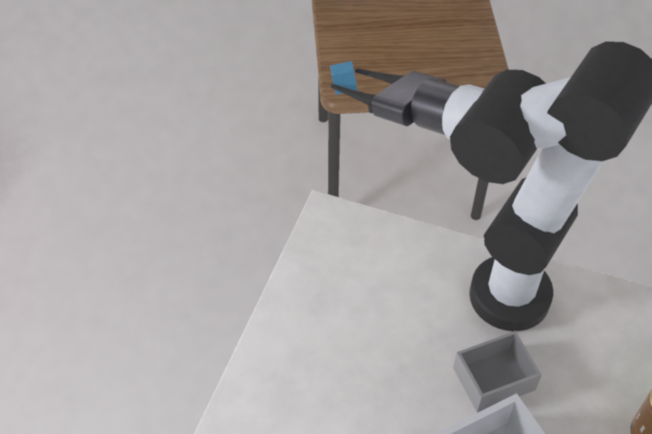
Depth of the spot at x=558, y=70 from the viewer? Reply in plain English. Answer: Along the camera's viewing axis, the spot at x=558, y=70 is 2.777 m out.
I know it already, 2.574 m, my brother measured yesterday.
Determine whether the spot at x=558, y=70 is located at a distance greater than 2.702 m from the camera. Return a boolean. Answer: False
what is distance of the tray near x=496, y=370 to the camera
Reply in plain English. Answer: In camera coordinates, the tray near x=496, y=370 has a depth of 1.296 m.
